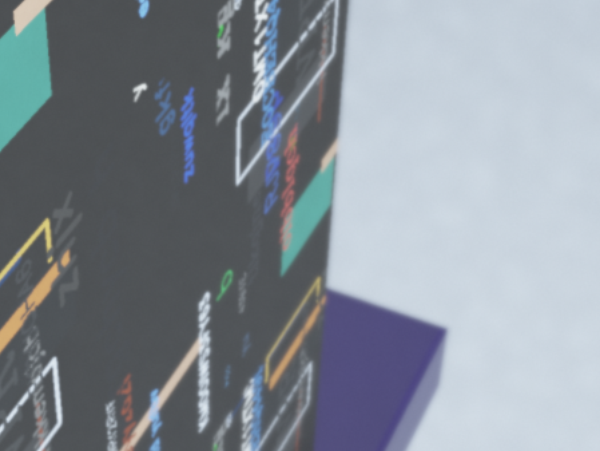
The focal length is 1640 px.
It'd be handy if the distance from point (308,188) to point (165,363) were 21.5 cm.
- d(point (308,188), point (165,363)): 6.5 cm
